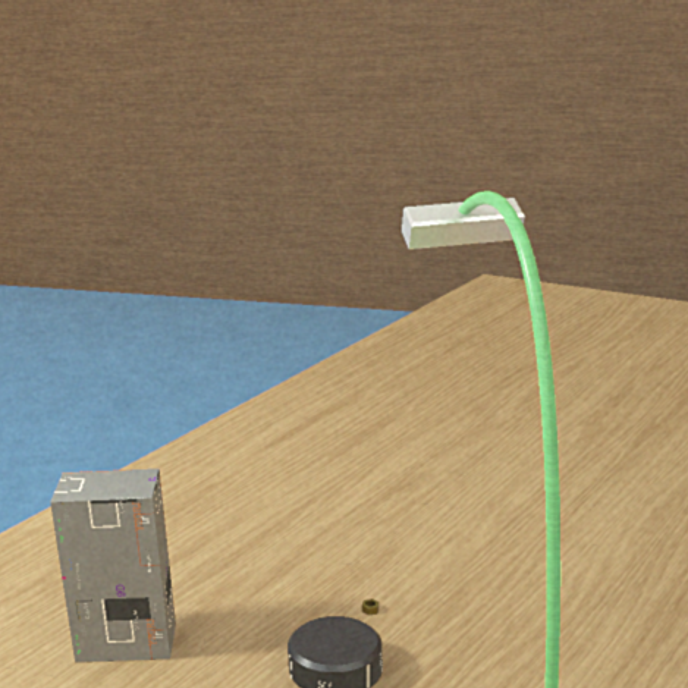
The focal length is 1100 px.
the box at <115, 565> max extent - 18.2 centimeters
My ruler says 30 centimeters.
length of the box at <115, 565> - 30 centimeters
